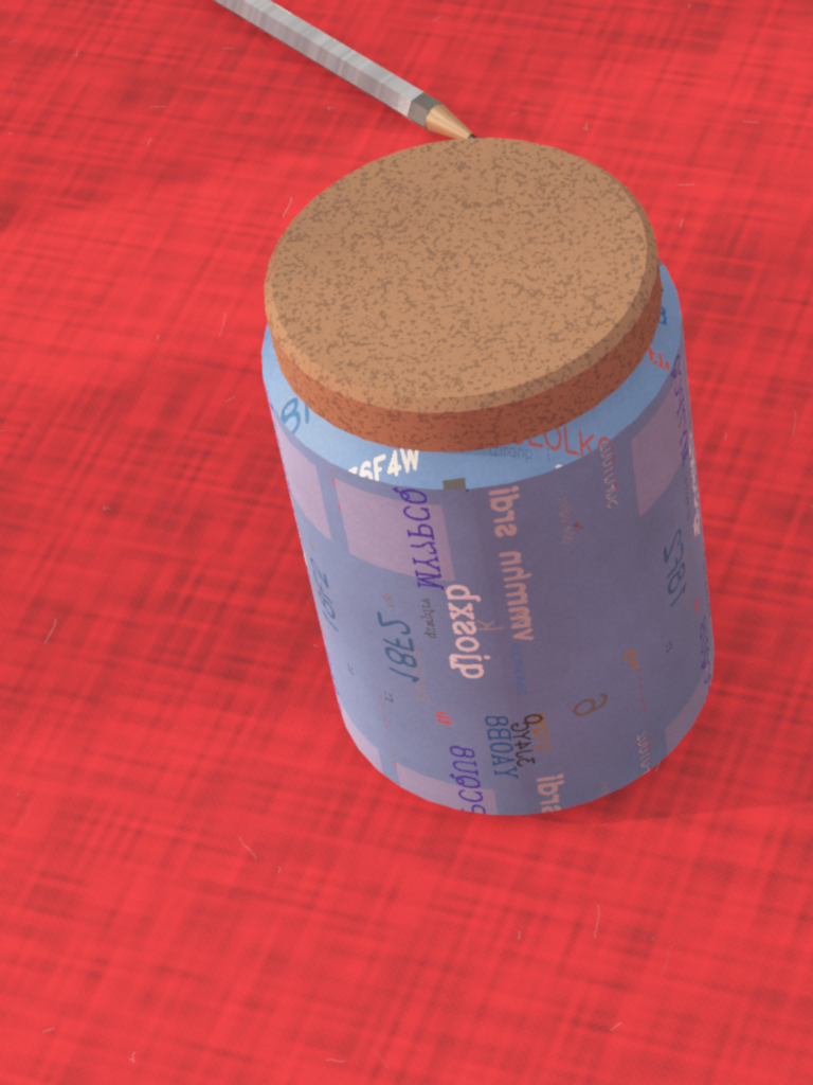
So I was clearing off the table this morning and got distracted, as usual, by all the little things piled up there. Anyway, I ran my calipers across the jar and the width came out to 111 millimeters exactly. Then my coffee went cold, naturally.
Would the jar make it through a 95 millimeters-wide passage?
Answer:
no
